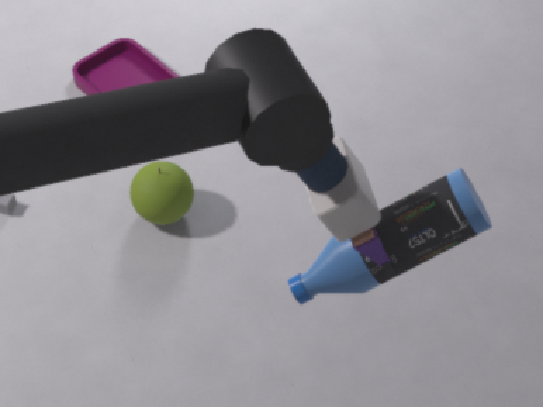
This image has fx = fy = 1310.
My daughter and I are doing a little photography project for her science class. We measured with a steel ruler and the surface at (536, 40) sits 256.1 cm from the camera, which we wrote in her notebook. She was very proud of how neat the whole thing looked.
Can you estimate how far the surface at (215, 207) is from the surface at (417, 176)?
Approx. 36.4 cm
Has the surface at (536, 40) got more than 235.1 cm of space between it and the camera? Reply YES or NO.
YES
